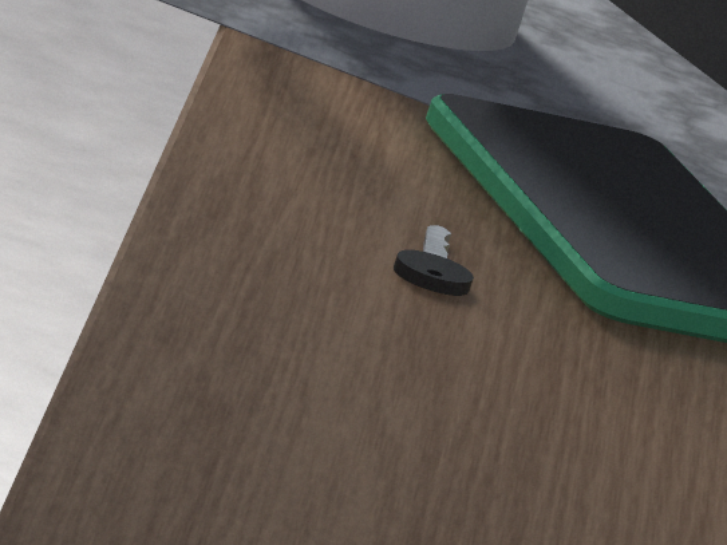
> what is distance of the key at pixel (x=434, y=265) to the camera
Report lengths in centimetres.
144 centimeters or so.
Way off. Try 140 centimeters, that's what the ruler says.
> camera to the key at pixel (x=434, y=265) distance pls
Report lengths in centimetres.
140 centimeters.
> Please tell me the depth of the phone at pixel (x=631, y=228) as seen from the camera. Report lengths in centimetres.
146 centimeters.
